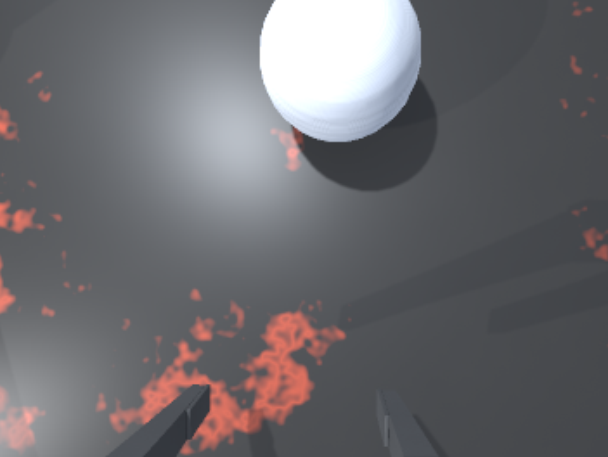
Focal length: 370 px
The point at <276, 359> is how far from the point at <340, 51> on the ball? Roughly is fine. 14 centimeters
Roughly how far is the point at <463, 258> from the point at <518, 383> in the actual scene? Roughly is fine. 6 centimeters
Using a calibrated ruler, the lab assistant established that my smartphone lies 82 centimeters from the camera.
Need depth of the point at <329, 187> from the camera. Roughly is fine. 19 centimeters
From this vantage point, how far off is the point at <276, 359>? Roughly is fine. 18 centimeters
